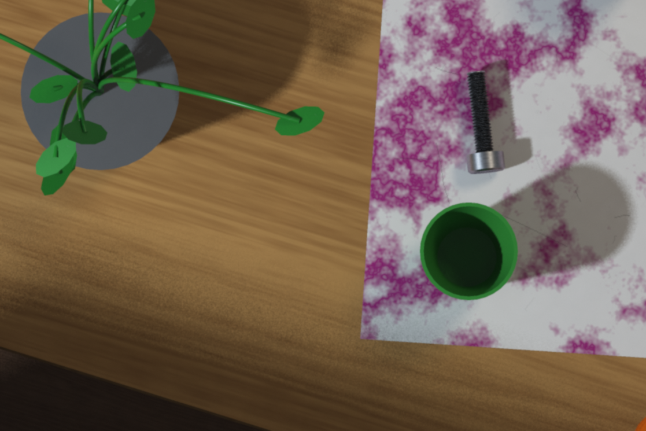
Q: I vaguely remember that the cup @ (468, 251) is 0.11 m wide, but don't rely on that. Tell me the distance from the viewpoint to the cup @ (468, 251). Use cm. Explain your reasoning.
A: Actual size ≈ 7.7 cm
Edge pixels: (434, 216), (503, 285)
Size in the image = √((503 - 434)² + (285 - 216)²) = 98 px
Focal length ≈ 3510 px
Depth = focal length × actual size / size in the image = 3510 × 7.7 / 98 = 275.8 cm
